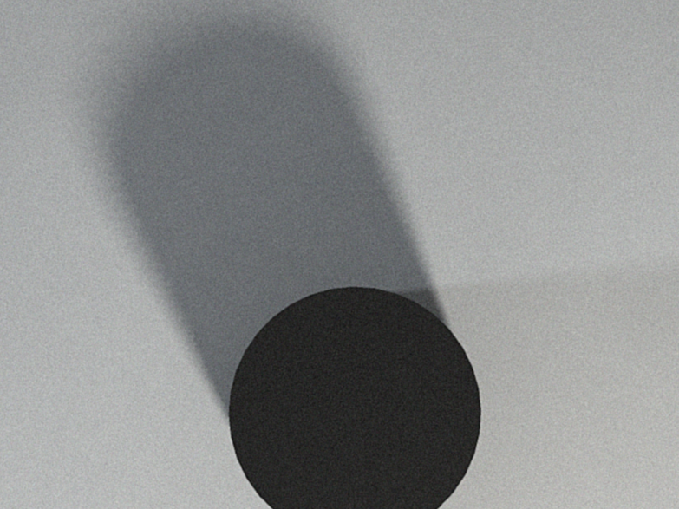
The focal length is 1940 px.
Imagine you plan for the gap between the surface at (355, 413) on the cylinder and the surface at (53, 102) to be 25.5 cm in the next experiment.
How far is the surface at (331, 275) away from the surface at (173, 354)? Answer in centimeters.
Around 3.5 cm.
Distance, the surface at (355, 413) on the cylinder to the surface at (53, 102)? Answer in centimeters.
Straight line: 9.2 cm.
